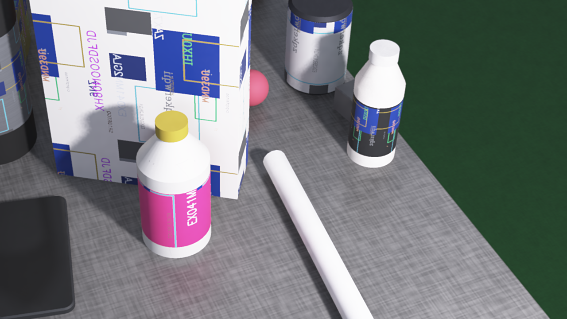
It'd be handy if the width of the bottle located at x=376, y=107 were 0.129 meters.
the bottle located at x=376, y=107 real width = 0.052 meters.
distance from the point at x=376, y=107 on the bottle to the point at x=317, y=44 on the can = 0.133 meters.
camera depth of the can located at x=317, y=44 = 1.073 meters.
